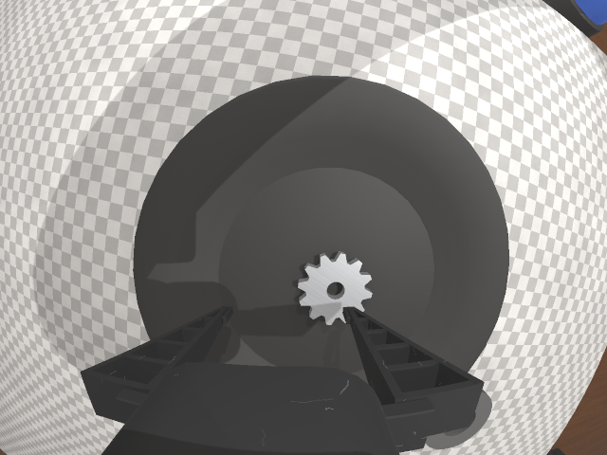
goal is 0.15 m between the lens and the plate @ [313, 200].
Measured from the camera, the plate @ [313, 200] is 0.174 m away.
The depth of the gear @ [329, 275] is 0.17 m.
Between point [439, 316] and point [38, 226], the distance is 0.331 m.
